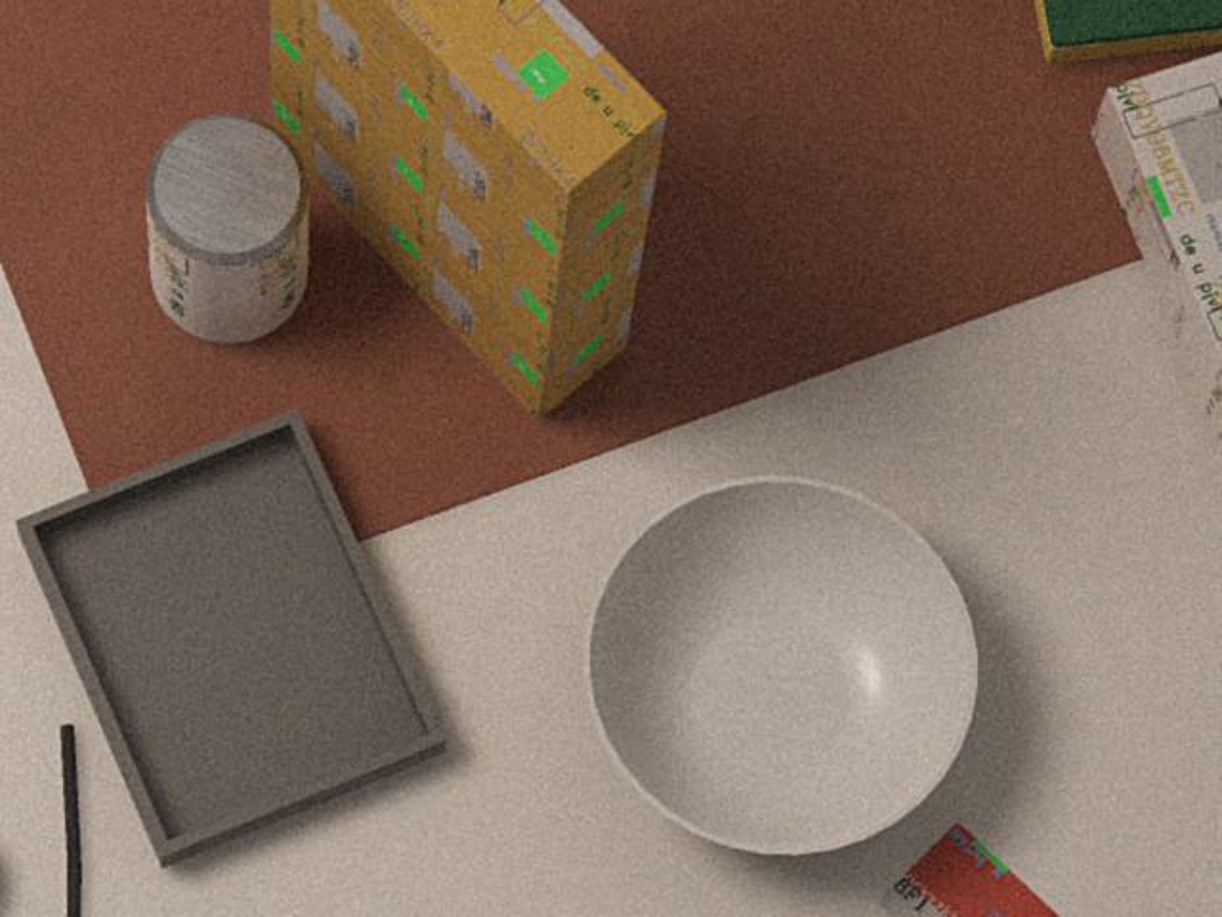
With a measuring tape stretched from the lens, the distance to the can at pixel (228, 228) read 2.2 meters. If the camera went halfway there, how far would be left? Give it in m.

1.1 meters

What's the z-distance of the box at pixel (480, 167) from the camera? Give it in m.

roughly 2.1 meters

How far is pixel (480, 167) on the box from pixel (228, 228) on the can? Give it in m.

roughly 0.14 meters

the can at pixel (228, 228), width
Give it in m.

roughly 0.07 meters

